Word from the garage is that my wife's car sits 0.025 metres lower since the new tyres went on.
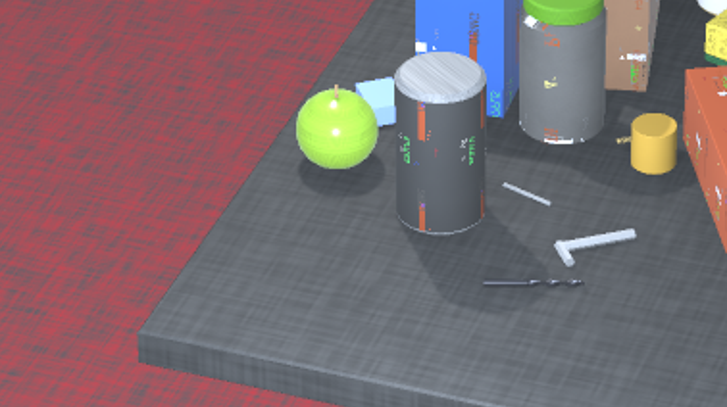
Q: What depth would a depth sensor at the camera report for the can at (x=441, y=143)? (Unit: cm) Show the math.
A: True size ≈ 6.5 cm
Opposite edges: (395, 143), (485, 143)
Size in the image = 485 - 395 = 90 px
Focal length ≈ 3910 px
Distance = focal length · true size / size in the image = 3910 · 6.5 / 90 = 282.4 cm
